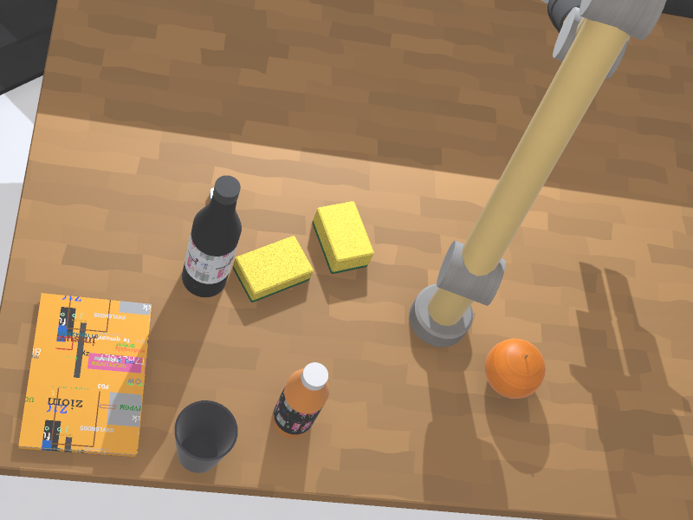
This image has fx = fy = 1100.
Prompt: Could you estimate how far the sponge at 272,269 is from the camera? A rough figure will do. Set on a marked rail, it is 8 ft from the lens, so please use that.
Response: 8 ft

